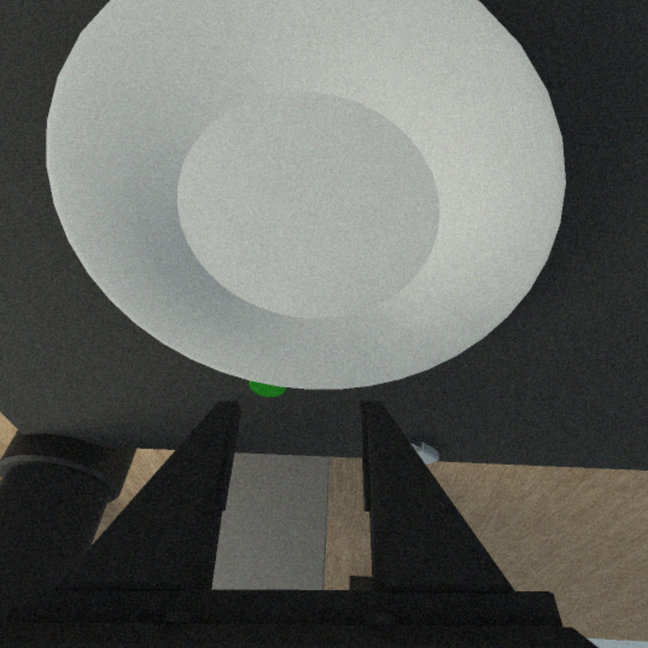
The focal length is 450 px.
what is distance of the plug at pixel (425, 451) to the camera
309 millimeters.
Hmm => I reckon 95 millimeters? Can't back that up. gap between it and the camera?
309 millimeters.
